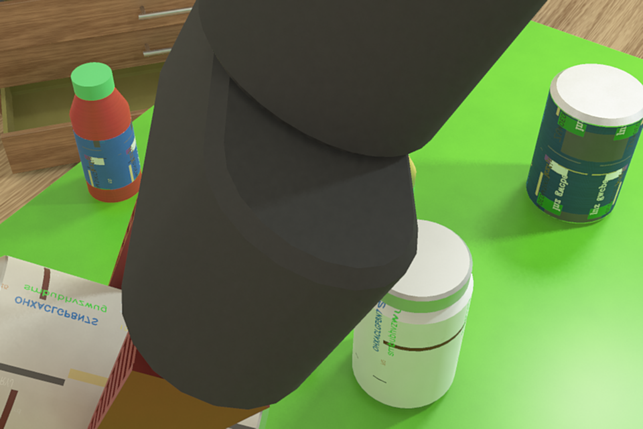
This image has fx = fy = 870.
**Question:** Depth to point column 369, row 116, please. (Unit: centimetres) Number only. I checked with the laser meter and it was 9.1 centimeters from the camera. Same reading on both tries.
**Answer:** 9.1

